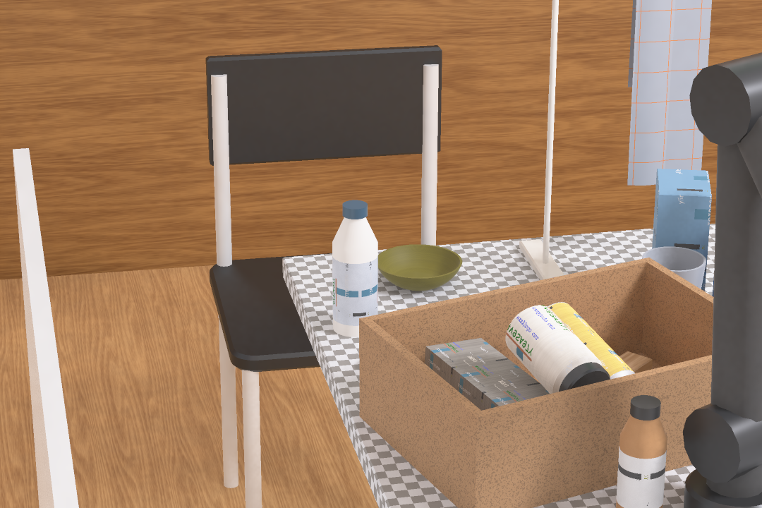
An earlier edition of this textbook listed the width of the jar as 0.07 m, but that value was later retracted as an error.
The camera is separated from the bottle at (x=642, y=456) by 1.94 m.
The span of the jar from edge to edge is 0.06 m.
